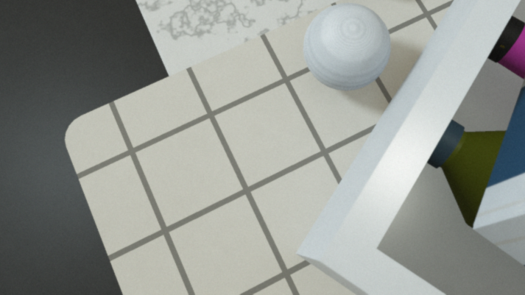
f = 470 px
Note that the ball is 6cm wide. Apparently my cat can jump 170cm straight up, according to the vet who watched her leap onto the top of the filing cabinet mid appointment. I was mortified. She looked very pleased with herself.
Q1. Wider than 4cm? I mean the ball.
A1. yes

